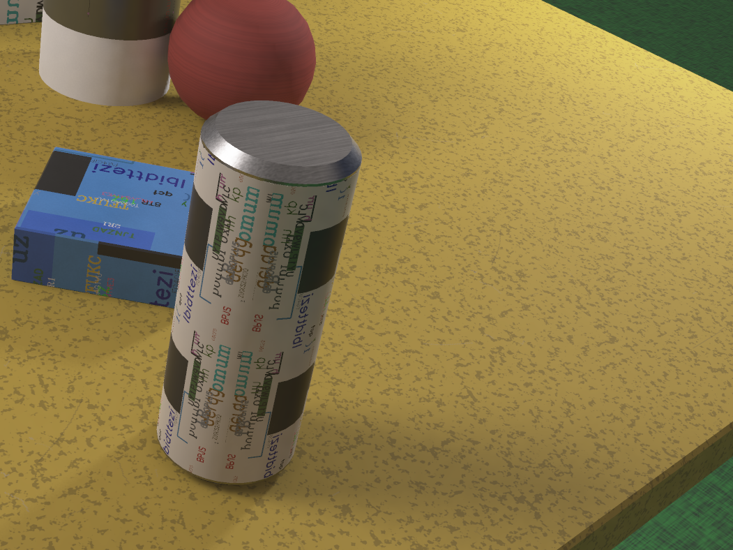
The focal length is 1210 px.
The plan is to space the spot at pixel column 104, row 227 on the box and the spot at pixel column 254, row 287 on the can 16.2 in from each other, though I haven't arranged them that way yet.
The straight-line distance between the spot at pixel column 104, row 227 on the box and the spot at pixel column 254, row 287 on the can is 5.9 in.
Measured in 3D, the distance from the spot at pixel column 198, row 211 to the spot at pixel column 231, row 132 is 1.1 in.
